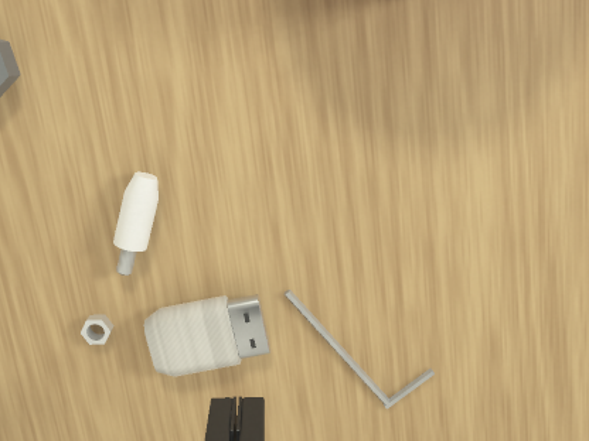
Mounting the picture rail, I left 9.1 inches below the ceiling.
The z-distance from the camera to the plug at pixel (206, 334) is 8.7 inches.
